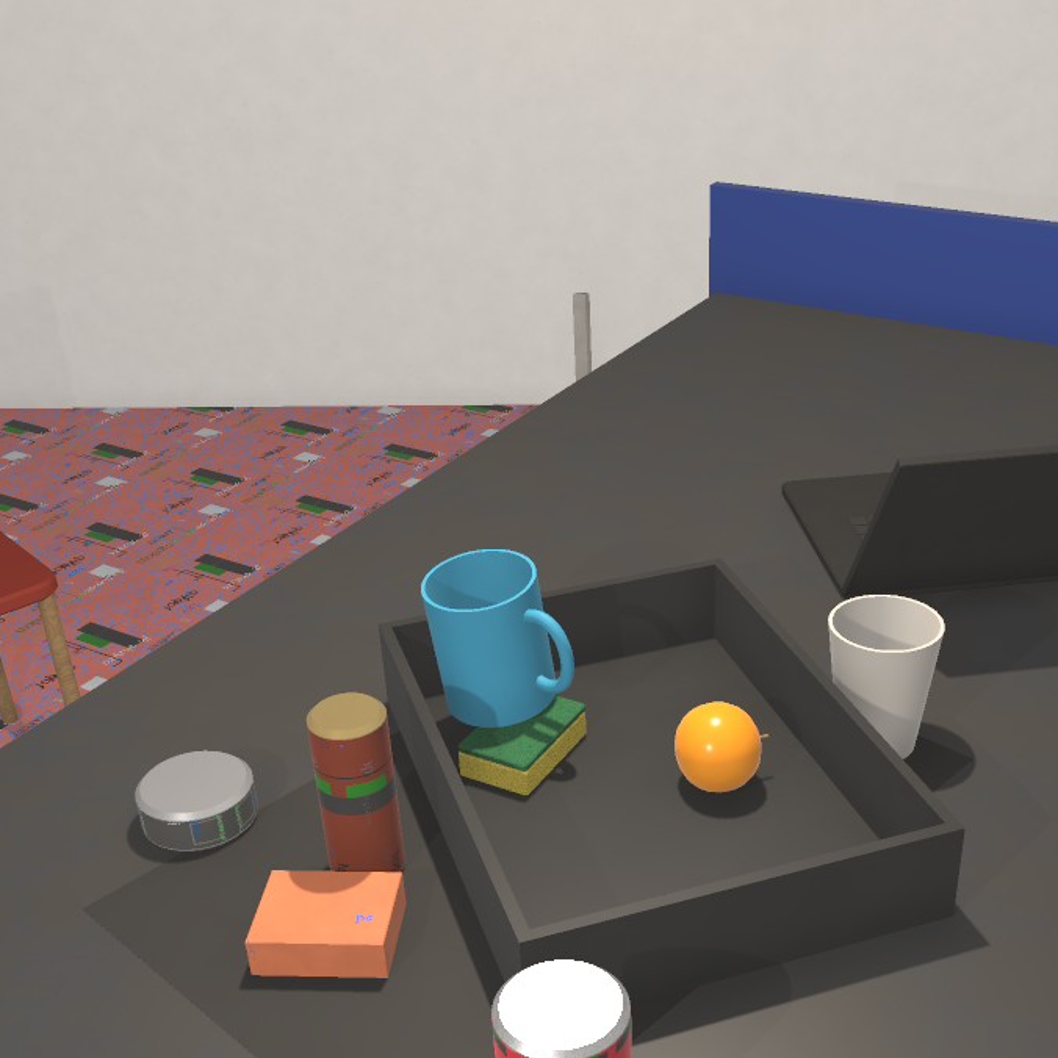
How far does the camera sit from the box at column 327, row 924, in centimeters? 96 cm
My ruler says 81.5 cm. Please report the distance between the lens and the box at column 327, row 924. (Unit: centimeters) 81.5 cm
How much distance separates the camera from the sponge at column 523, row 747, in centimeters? 94.9 cm
